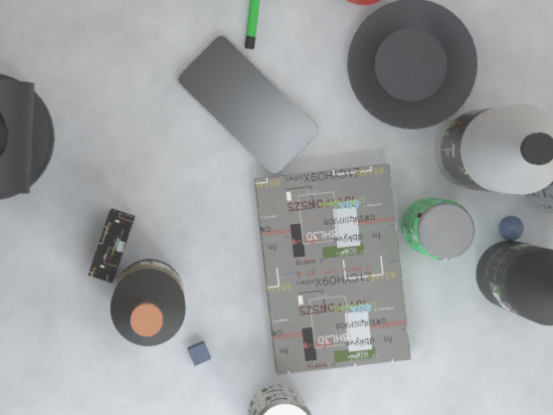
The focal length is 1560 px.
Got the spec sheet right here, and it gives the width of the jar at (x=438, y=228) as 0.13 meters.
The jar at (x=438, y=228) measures 0.13 meters across.
